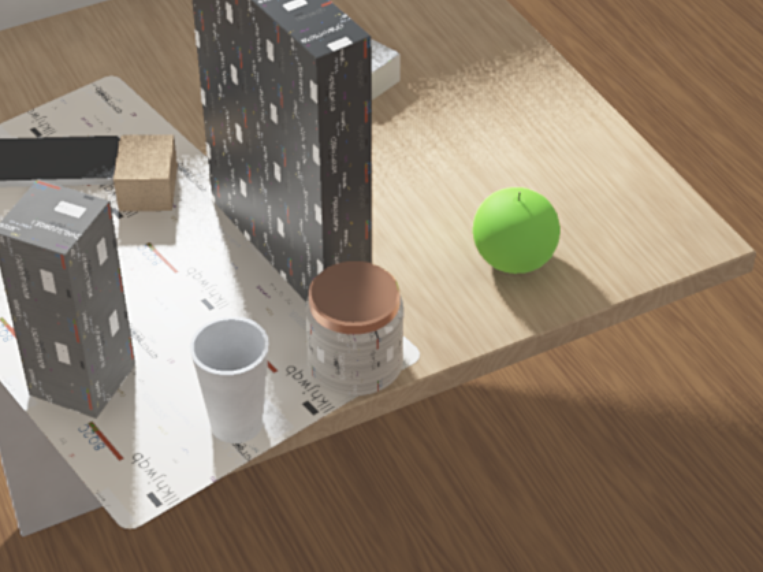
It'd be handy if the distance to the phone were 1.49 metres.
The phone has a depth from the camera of 1.67 metres.
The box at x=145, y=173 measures 0.06 metres across.
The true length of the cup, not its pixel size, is 0.11 metres.
